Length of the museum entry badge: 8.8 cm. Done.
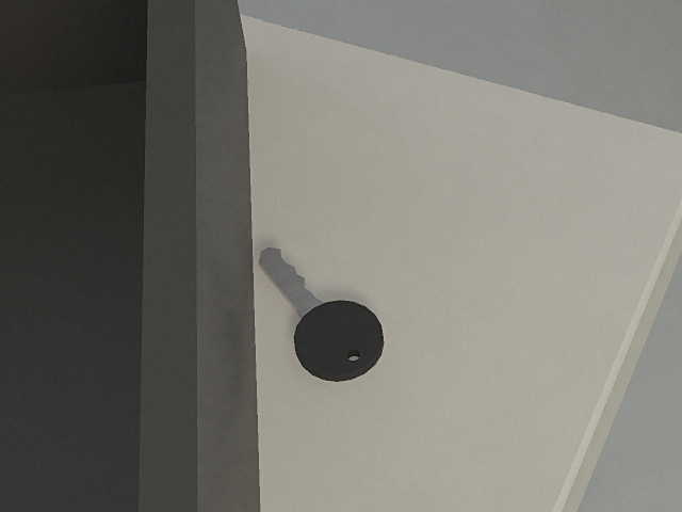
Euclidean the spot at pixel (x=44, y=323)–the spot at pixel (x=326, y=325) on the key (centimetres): 8.8
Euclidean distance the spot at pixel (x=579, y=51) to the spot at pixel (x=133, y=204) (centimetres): 122.9
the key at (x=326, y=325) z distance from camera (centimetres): 51.6
